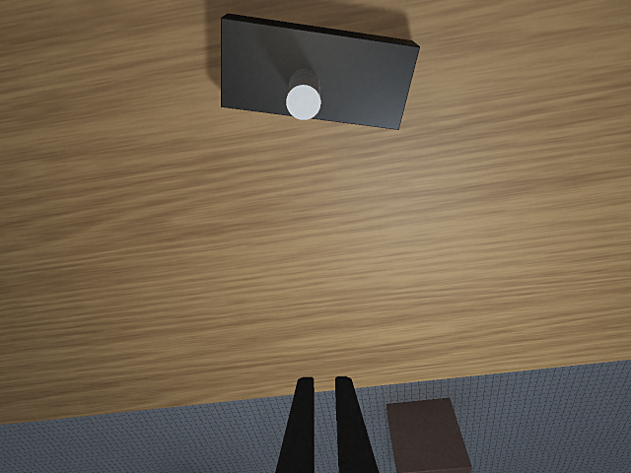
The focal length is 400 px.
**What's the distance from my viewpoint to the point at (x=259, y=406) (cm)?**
223.7 cm

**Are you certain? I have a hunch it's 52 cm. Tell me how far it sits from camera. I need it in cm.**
223.7 cm

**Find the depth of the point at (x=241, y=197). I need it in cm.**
46.8 cm

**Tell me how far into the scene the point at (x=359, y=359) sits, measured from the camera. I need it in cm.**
63.3 cm

